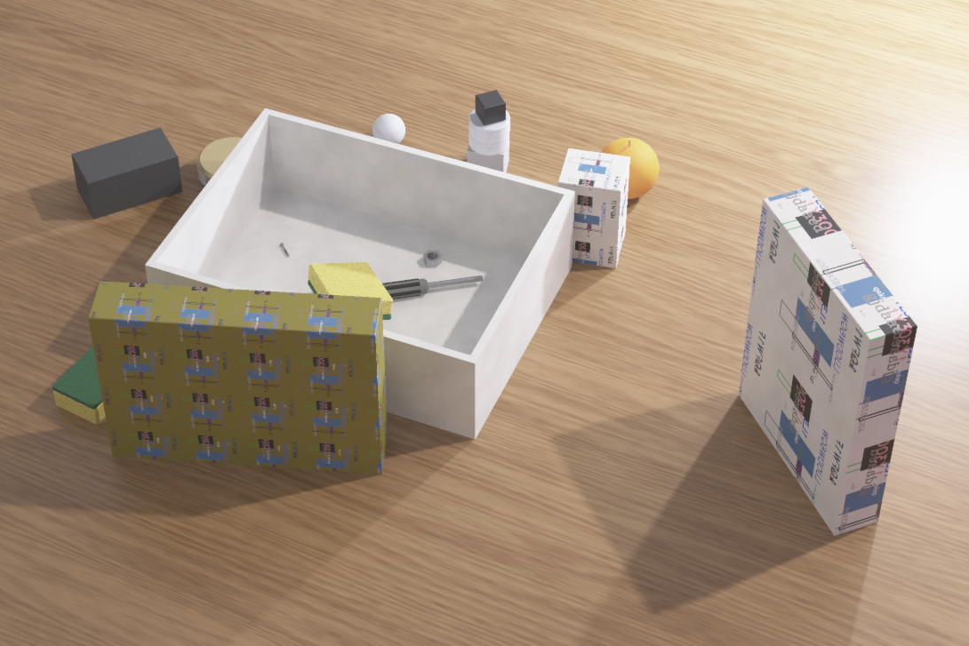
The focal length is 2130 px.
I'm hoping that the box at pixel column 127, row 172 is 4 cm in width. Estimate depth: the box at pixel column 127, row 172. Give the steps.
Actual span ≈ 8.3 cm
Endpoints: (117, 140), (137, 205)
Span in pixels = sqrt((137 - 117)^2 + (205 - 140)^2) = 68 px
Distance = focal length * actual span / span in pixels = 2130 * 8.3 / 68 = 260.0 cm
